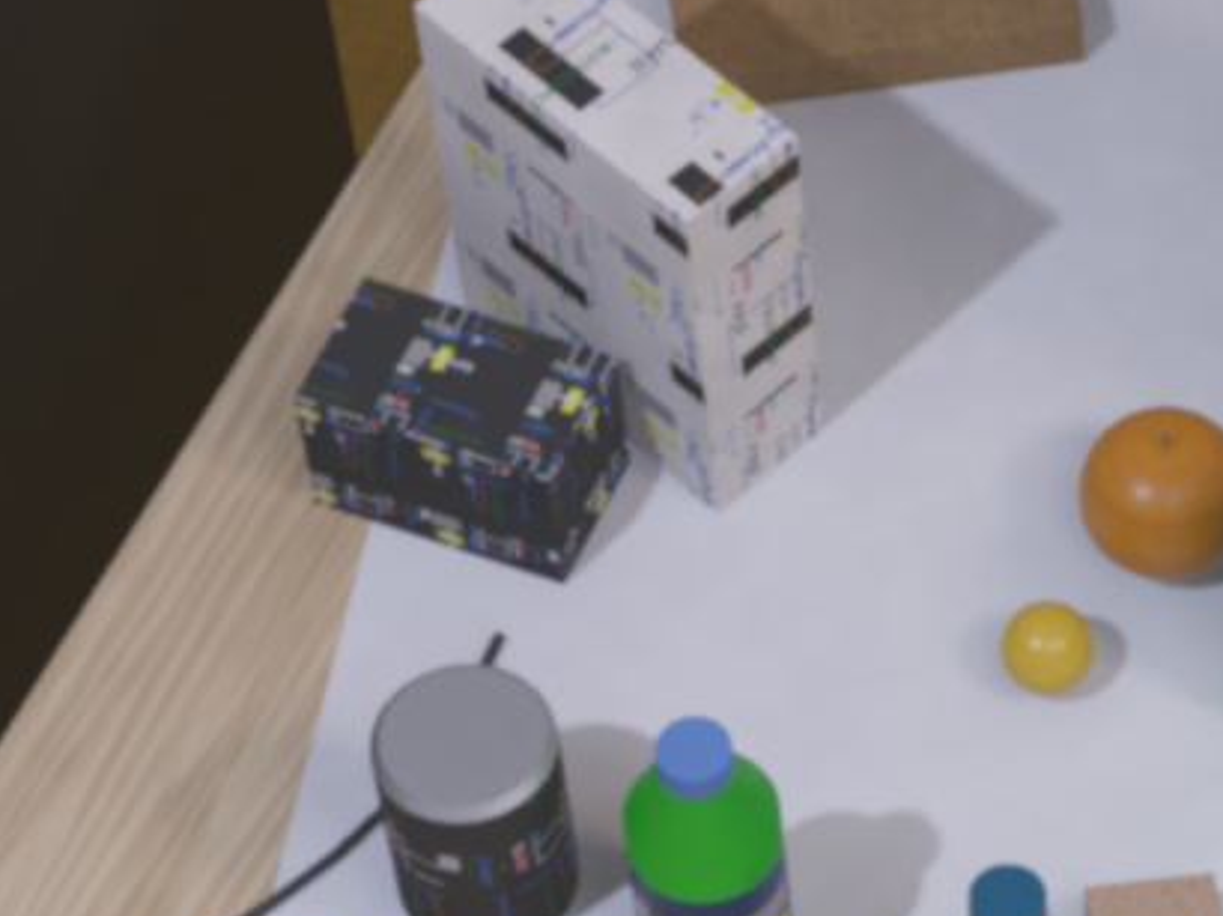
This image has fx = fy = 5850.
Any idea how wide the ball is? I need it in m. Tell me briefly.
Width-wise, the ball comes in at 0.04m.
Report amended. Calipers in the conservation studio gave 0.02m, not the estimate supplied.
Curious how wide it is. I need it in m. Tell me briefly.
The ball measures 0.02m across.
